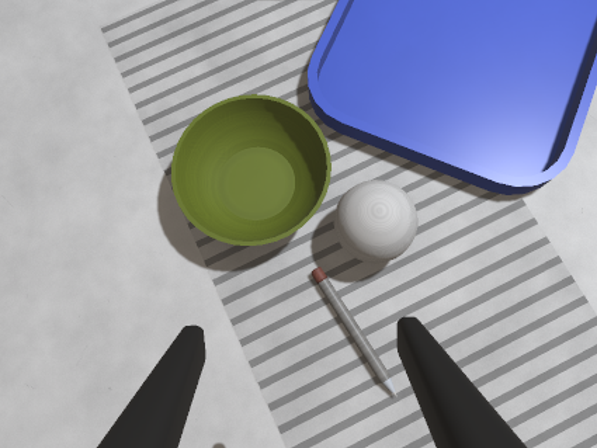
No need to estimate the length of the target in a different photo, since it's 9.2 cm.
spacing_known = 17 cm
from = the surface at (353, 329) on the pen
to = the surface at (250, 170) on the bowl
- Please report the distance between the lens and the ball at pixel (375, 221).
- 38.6 cm
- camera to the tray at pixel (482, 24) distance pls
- 49.7 cm
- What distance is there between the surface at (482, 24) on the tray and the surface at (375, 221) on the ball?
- 25.5 cm
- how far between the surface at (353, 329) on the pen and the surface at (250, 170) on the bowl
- 17 cm
